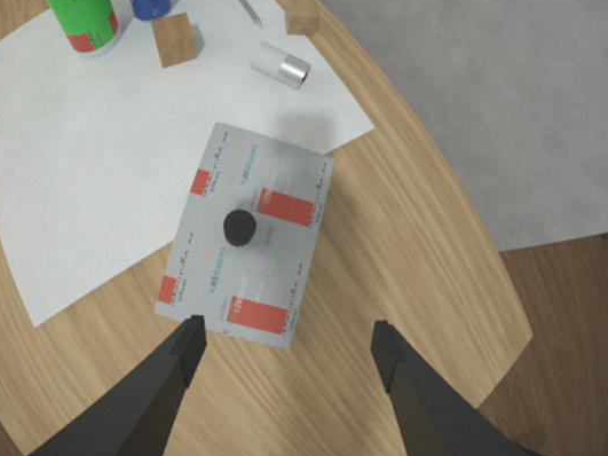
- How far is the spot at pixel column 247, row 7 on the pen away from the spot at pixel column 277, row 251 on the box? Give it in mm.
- 312 mm
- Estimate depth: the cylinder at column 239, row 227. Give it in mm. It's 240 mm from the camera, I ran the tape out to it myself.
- 240 mm
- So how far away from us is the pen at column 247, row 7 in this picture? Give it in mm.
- 339 mm
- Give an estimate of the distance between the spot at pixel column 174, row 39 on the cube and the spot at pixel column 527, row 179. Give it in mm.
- 705 mm
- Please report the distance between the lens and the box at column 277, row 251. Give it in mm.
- 283 mm
